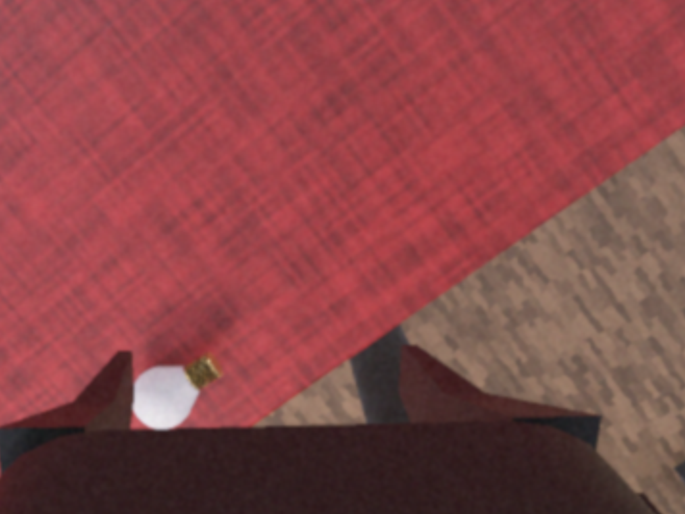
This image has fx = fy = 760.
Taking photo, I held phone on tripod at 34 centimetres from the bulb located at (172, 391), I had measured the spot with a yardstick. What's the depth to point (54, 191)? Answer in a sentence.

The depth is 33.9 centimetres.

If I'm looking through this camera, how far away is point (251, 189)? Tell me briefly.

34.8 centimetres.

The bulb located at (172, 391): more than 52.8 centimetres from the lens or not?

no

